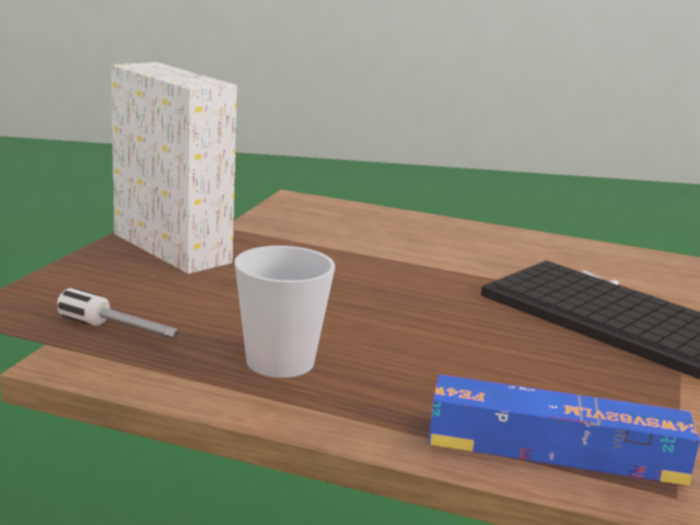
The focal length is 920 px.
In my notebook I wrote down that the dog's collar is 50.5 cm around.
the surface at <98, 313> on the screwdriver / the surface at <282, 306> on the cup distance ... 20.2 cm
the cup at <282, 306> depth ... 76 cm
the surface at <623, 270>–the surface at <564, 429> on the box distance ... 47.6 cm
